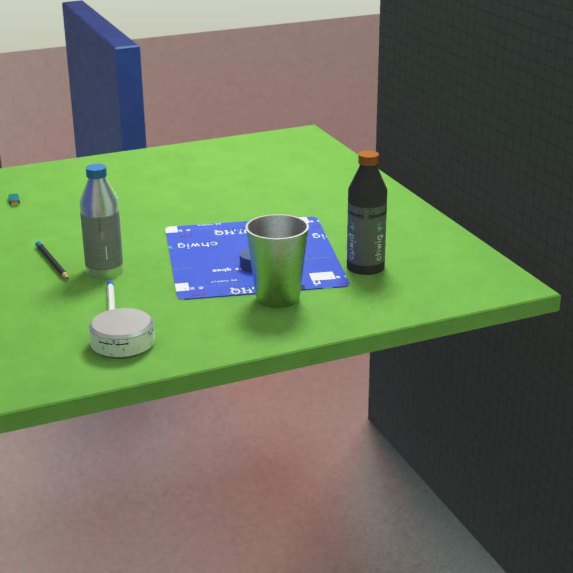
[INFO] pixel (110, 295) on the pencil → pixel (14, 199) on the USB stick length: 44 centimeters
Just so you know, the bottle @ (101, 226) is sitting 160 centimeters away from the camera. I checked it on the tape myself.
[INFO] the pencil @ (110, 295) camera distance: 157 centimeters
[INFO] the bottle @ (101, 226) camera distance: 160 centimeters
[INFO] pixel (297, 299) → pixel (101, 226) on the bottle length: 30 centimeters
